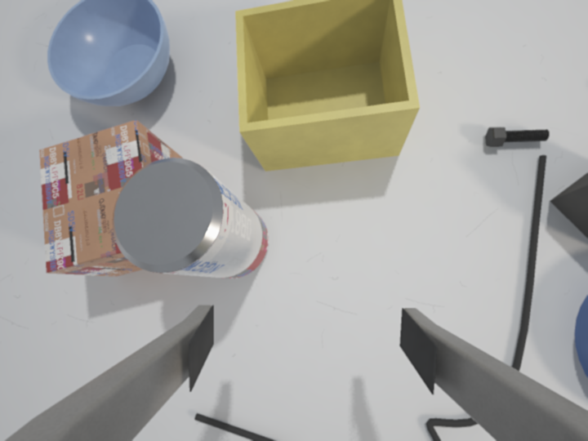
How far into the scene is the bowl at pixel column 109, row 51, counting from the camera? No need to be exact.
35 centimeters or so.
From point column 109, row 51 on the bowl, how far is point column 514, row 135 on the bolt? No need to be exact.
About 40 centimeters.
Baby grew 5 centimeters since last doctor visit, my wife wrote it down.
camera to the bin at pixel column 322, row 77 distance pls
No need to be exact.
It's about 31 centimeters away.
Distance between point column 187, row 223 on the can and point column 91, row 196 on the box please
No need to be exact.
approx 11 centimeters
